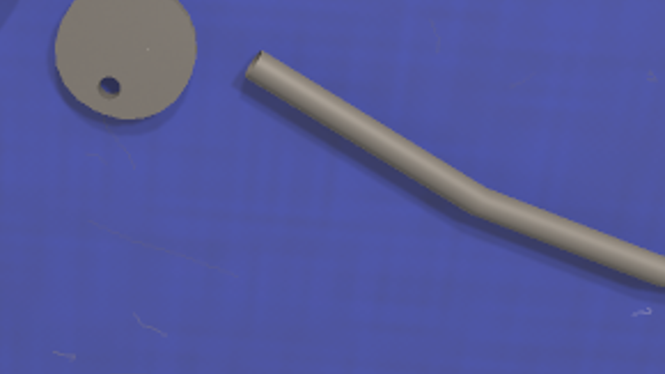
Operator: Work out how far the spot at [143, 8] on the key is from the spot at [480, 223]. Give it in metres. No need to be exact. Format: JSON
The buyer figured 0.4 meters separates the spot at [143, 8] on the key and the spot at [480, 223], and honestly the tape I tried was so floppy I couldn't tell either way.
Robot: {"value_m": 0.07}
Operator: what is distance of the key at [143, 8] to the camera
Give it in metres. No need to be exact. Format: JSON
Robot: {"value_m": 0.15}
